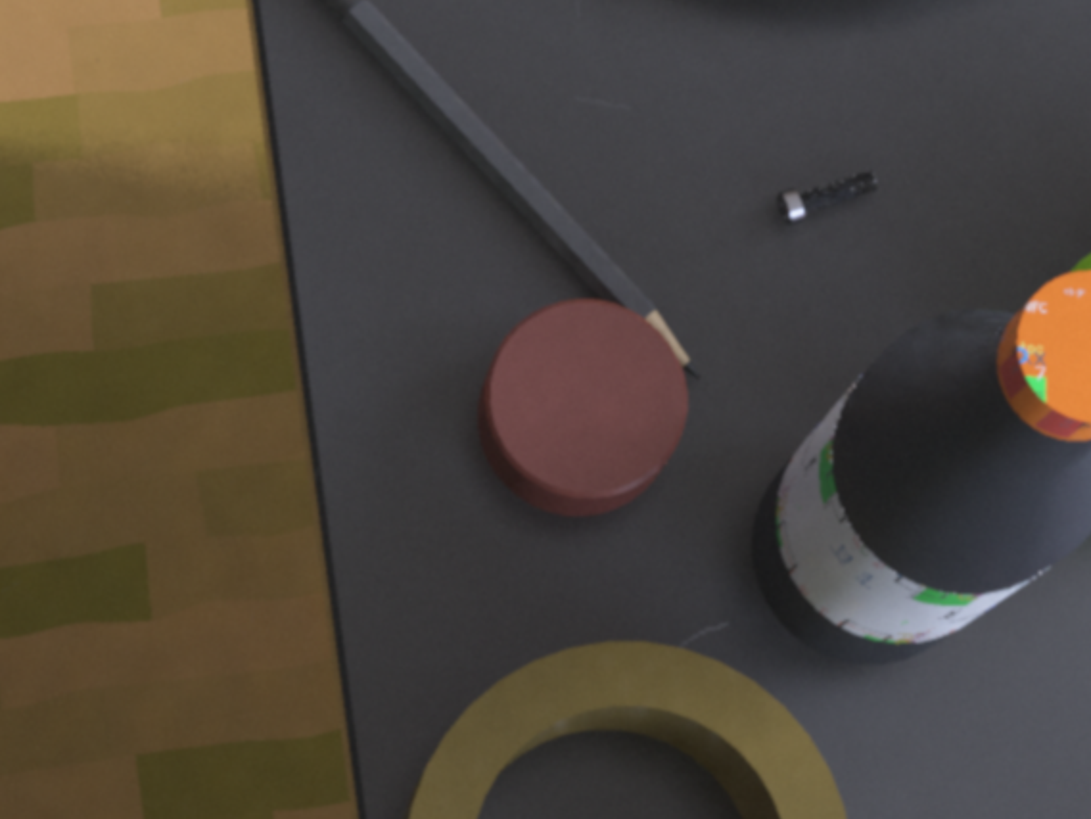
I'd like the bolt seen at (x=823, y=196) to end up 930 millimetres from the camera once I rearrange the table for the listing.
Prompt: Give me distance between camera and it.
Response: 896 millimetres

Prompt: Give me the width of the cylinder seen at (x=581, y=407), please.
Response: 50 millimetres

